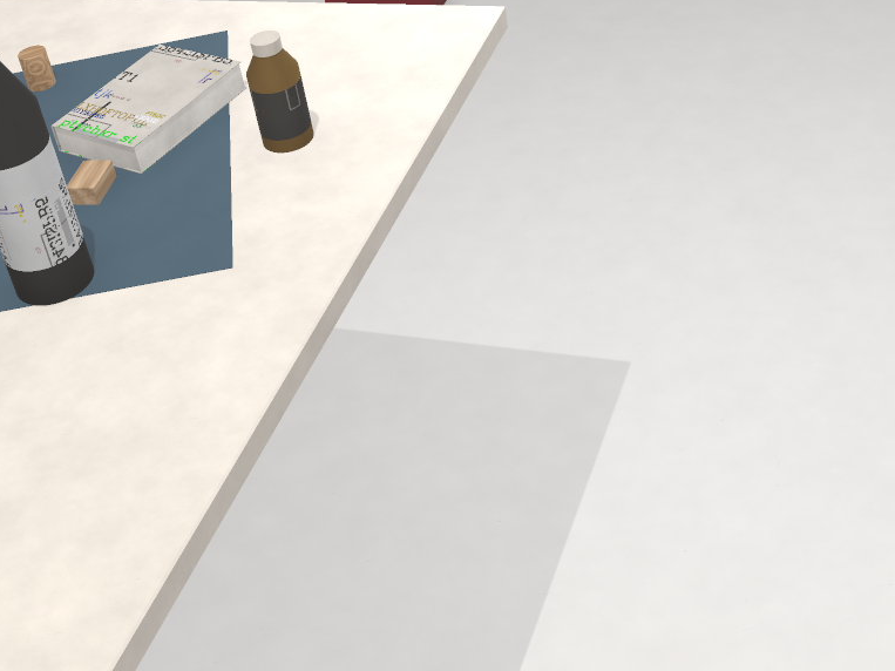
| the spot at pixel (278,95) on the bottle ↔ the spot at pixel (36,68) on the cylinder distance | 0.36 m. |
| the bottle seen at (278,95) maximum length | 0.12 m. |
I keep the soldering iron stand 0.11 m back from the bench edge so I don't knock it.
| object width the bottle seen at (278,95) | 0.05 m. |
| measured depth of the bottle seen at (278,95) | 1.57 m. |
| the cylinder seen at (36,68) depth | 1.8 m. |
